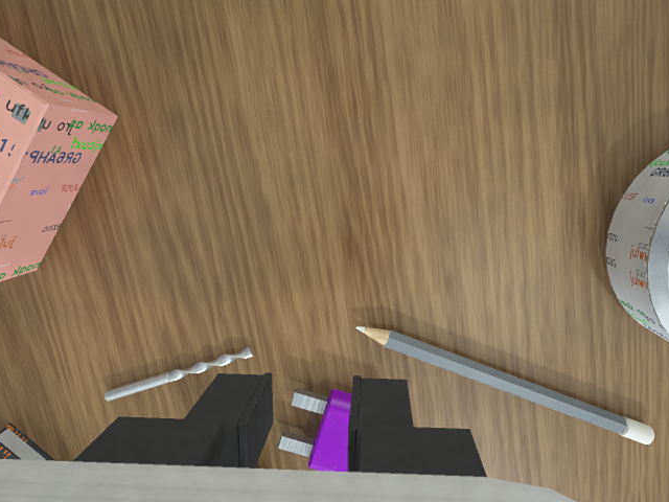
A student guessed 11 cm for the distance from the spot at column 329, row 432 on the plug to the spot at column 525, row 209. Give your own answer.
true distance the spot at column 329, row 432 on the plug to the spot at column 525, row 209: 12.3 cm
